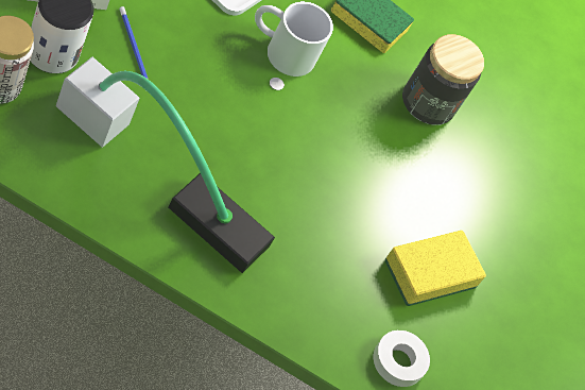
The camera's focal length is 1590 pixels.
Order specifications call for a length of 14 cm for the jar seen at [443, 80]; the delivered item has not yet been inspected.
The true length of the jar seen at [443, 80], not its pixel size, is 13 cm.
